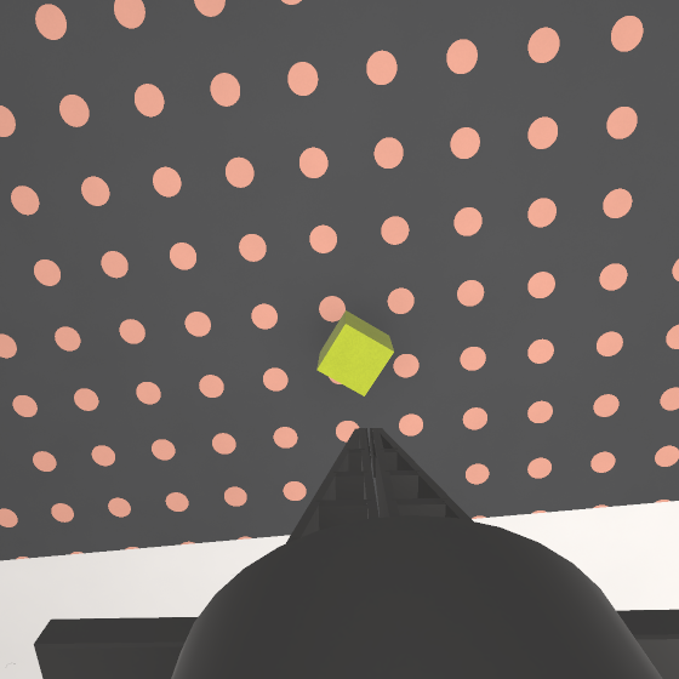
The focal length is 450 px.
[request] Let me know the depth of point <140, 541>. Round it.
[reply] 0.26 m
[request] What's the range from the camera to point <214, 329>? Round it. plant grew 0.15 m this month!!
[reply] 0.22 m
